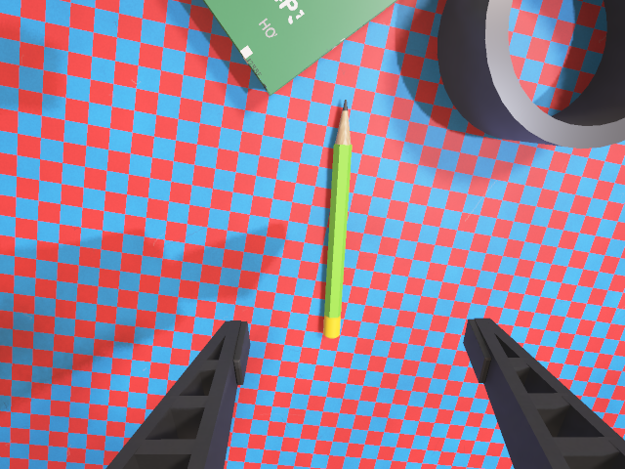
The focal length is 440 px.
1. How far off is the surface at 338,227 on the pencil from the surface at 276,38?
9 centimeters.
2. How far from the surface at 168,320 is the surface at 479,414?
19.2 centimeters.
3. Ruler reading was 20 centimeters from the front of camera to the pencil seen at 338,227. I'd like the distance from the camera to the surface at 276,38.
16.4 centimeters.
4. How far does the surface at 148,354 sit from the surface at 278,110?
13.1 centimeters.
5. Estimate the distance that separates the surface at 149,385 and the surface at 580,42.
25.7 centimeters.
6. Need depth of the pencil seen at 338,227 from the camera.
20 centimeters.
